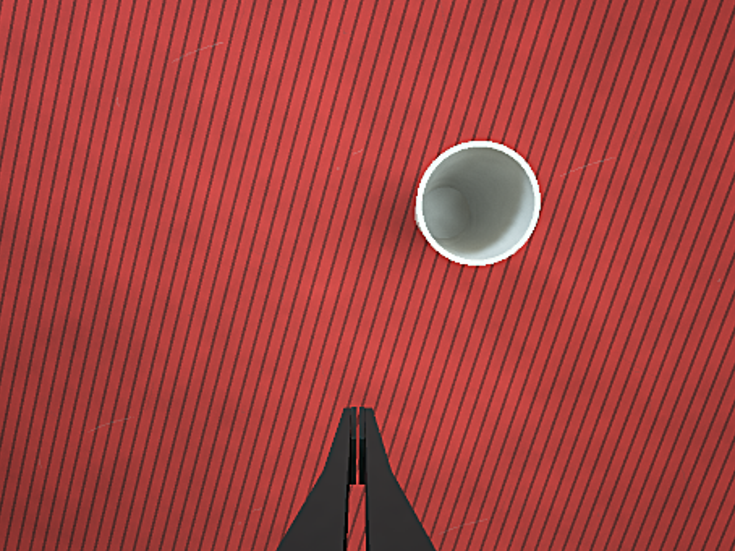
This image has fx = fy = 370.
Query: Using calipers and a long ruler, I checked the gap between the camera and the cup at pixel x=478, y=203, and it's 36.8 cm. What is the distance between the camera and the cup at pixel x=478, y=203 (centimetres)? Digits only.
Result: 36.8
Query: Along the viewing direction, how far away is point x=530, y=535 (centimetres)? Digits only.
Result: 44.2
